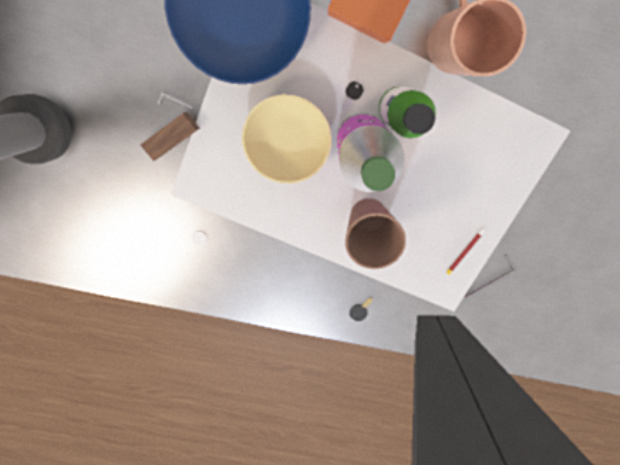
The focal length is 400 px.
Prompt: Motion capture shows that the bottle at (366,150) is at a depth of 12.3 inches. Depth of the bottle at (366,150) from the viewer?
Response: 12.3 inches

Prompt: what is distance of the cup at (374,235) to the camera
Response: approximately 18.5 inches

